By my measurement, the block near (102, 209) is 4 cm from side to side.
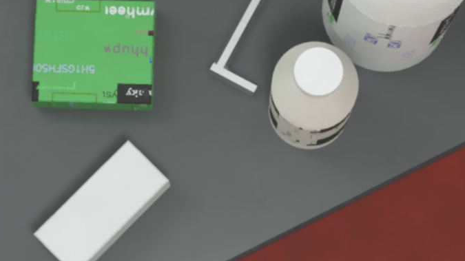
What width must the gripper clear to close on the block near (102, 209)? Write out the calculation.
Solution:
Actual size ~ 4.0 cm (given)
There's nothing to calculate: the width is 4.0 cm.
